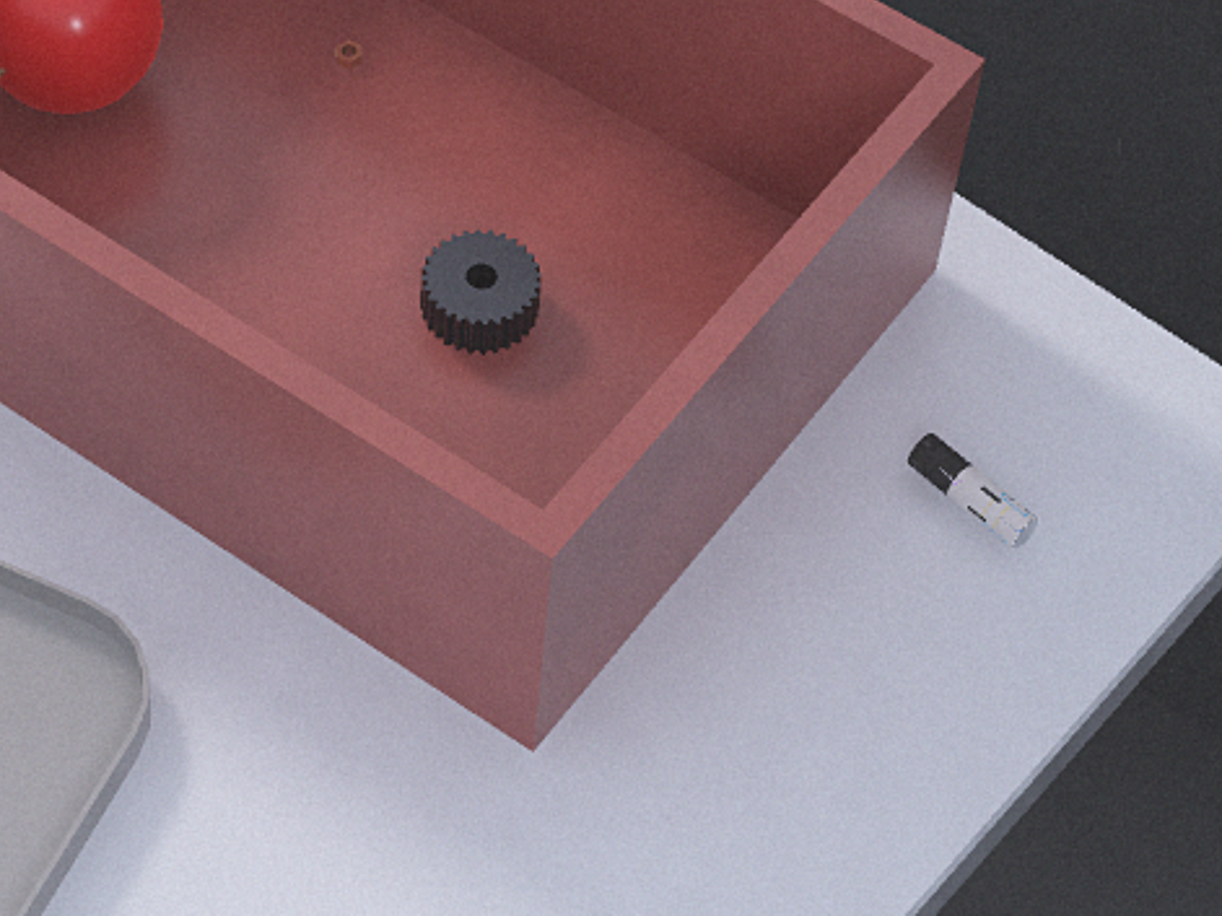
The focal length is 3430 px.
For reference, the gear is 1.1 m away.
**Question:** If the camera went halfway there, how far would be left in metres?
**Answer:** 0.55 m

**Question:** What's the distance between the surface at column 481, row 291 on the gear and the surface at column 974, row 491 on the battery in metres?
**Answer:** approximately 0.17 m

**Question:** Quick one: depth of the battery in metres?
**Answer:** approximately 1.07 m

